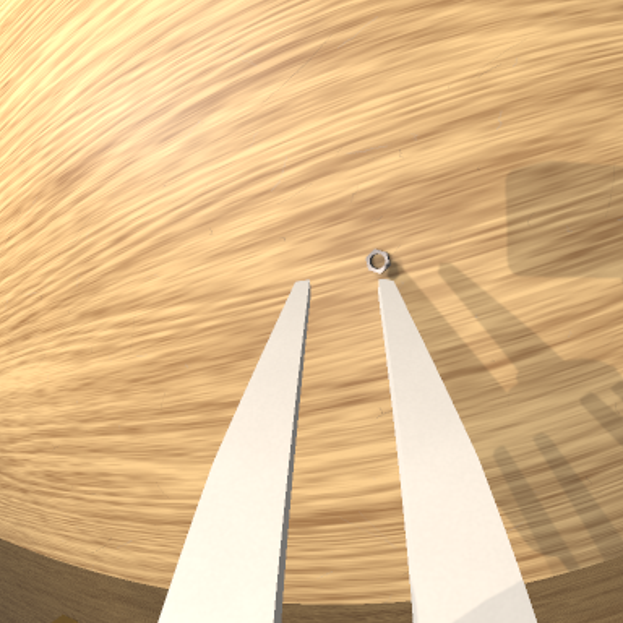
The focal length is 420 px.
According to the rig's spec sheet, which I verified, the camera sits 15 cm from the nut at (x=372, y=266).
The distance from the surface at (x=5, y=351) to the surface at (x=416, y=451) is 29.9 cm.
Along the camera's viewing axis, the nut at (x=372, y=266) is 15 cm out.
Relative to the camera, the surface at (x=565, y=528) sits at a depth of 13.9 cm.
